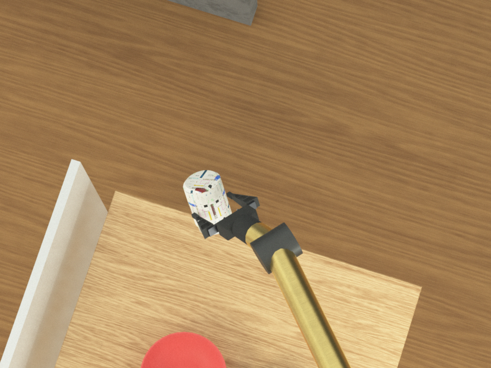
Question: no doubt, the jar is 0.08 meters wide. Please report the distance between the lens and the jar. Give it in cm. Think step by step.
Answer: True size = 8.0 cm (as stated)
Edge pixels: (189, 203), (224, 191)
Size in the image = √((224 - 189)² + (203 - 191)²) = 37 px
Focal length ≈ 1760 px
Distance = focal length · true size / size in the image = 1760 · 8.0 / 37 = 380.5 cm
